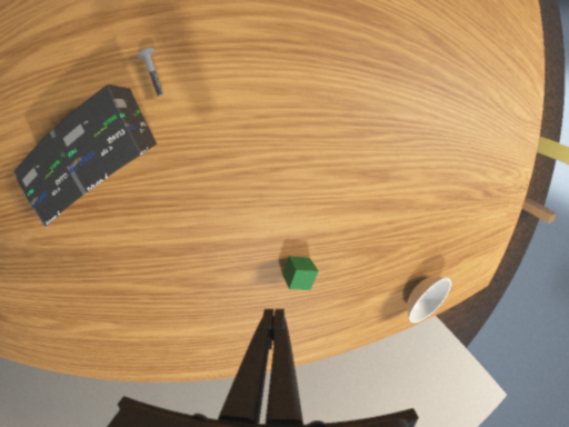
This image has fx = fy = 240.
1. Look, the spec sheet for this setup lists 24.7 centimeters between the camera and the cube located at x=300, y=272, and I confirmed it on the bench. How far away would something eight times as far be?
That comes to 197.6 centimeters.
